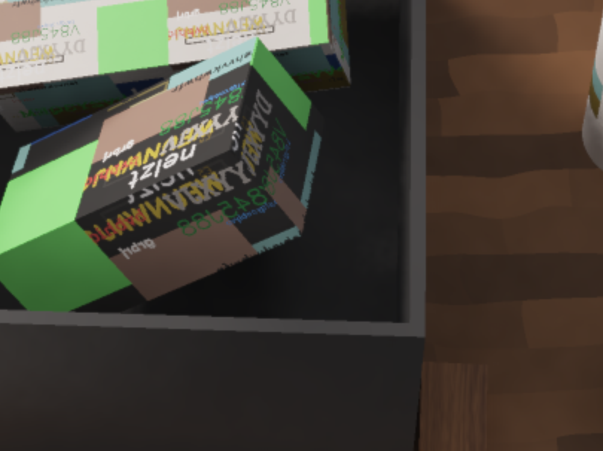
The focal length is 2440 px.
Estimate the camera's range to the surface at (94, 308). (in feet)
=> 4.5 ft
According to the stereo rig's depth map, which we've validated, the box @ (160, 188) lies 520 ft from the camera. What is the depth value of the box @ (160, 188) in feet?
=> Roughly 4.3 ft. The 520 ft figure must have the wrong number or unit.
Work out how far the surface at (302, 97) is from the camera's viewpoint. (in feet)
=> 4.5 ft
